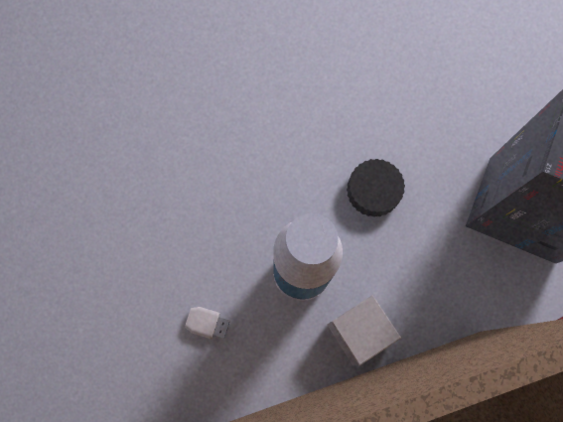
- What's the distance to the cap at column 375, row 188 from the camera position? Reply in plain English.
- The distance from the camera to the cap at column 375, row 188 is 45.4 cm.
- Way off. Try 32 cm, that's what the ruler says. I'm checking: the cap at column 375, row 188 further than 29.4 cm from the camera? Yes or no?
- Yes.
